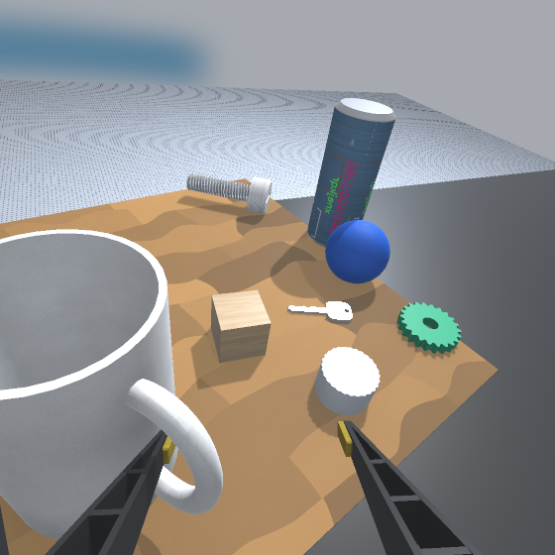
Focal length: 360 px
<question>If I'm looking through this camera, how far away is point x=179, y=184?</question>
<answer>2.348 metres</answer>
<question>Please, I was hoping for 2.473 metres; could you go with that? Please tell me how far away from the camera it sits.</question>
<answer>2.348 metres</answer>
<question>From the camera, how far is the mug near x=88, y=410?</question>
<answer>0.109 metres</answer>
